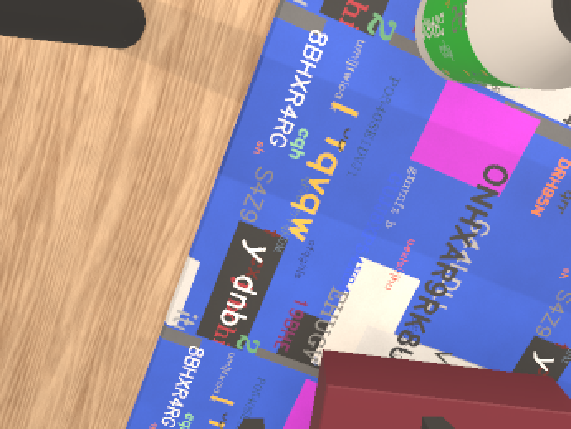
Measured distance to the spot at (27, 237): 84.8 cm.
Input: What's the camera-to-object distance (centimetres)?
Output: 84.8 cm
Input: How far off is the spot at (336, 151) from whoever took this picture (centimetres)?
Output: ~22.7 cm
